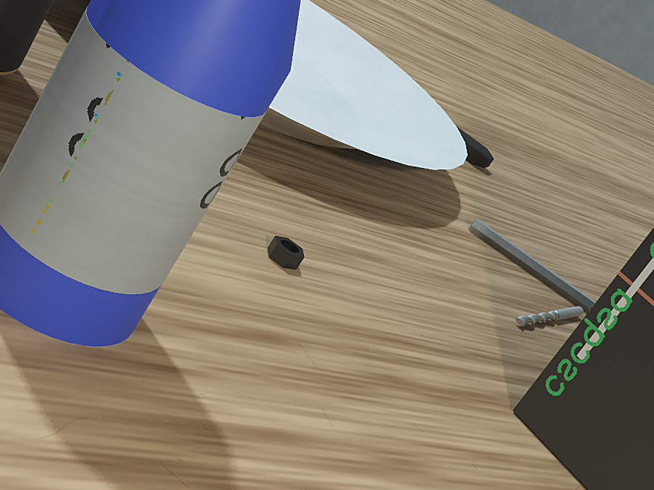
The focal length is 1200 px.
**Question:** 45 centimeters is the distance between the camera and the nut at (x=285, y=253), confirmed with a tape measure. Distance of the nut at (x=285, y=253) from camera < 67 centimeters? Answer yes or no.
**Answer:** yes

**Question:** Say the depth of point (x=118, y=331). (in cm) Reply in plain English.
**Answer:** Depth: 34 centimeters.

